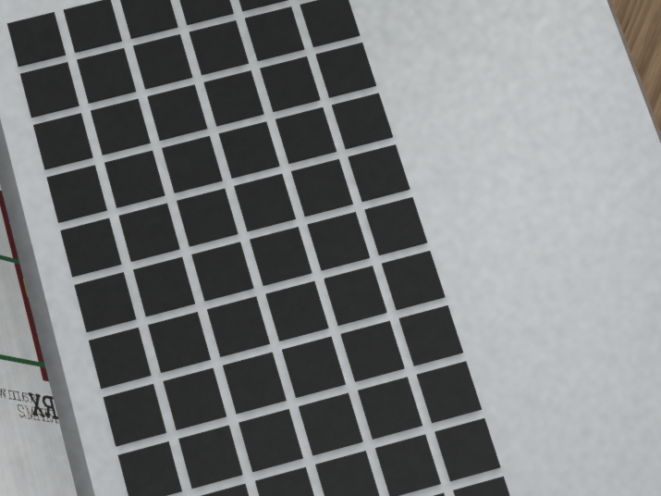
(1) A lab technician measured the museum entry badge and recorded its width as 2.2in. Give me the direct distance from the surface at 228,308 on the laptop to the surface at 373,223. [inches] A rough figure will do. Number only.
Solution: 2
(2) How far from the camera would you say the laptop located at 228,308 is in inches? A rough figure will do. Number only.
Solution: 24
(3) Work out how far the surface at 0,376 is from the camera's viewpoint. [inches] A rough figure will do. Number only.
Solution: 22
